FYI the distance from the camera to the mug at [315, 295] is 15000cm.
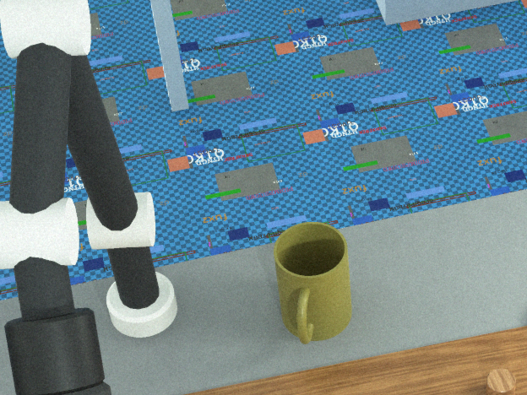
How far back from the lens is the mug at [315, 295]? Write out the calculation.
15000cm can't be right, so I'll go by the picture.
Real size ≈ 7.7 cm
Edge pixels: (278, 286), (349, 277)
Size in the image = √((349 − 278)² + (286 − 277)²) = 72 px
Focal length ≈ 1440 px
Distance = focal length × real size ÷ size in the image = 1440 × 7.7 ÷ 72 = 154.0 cm
